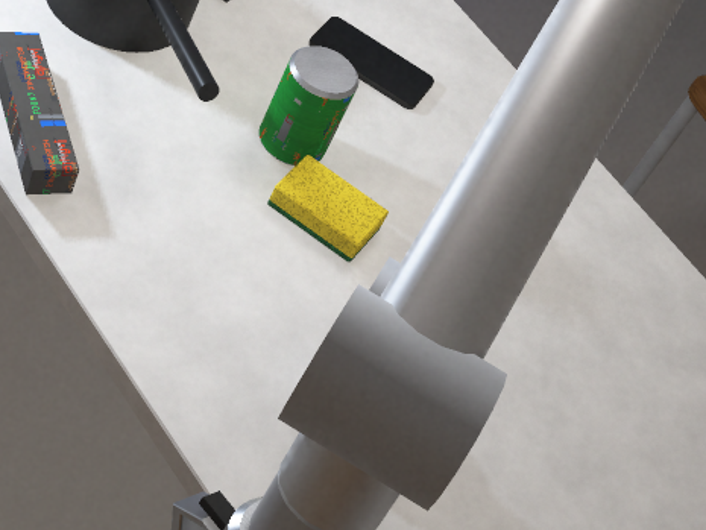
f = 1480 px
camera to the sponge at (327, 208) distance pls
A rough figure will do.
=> About 5 feet
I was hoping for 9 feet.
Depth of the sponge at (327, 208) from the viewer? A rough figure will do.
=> About 5 feet
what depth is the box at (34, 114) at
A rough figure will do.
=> About 5 feet
